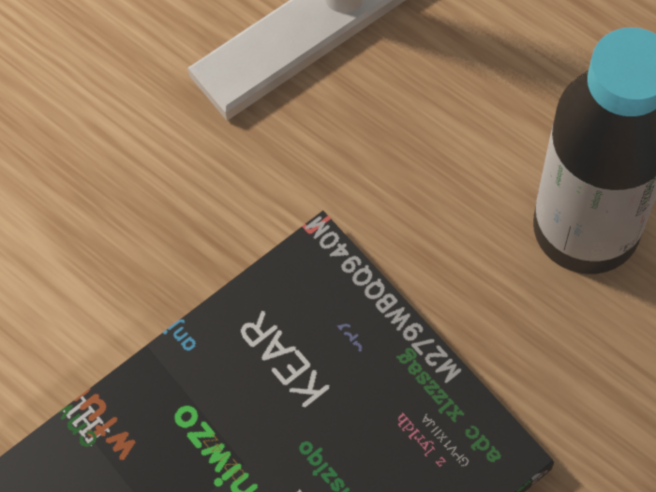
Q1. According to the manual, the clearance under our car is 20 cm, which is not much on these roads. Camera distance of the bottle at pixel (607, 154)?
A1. 62.7 cm.

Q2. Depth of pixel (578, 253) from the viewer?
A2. 70.7 cm.

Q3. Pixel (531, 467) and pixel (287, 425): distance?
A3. 10.1 cm.

